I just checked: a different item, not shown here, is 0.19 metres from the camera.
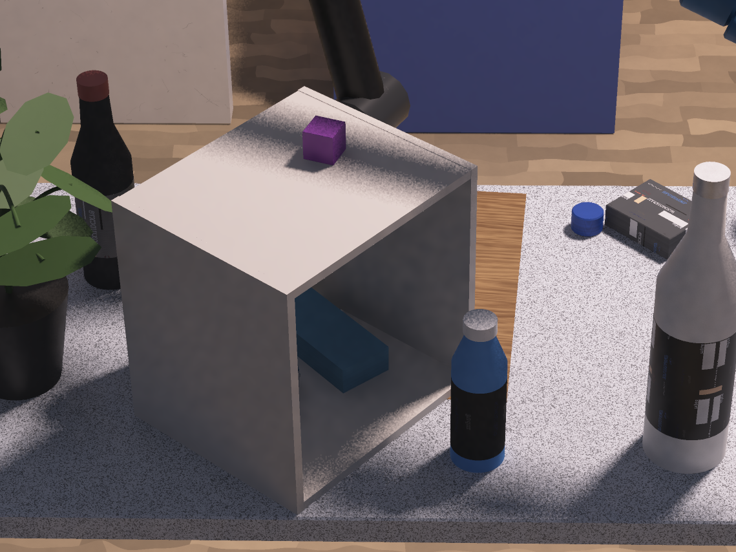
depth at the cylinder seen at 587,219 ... 2.1 metres.
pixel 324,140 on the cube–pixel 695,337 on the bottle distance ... 0.4 metres.
